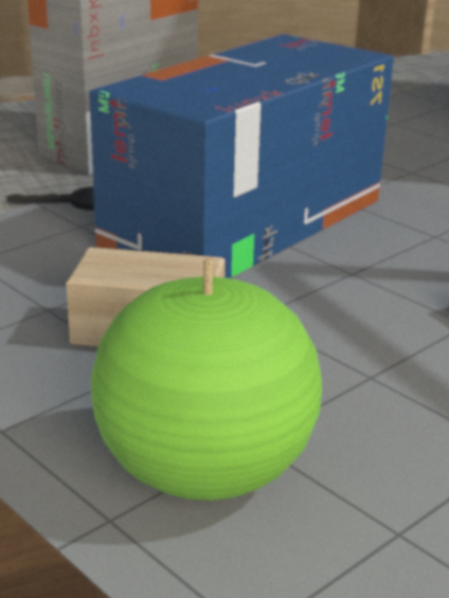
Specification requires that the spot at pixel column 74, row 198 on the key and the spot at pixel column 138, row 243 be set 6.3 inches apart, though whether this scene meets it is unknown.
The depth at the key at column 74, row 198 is 18.6 inches.
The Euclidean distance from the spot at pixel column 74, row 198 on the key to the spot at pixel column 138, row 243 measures 3 inches.
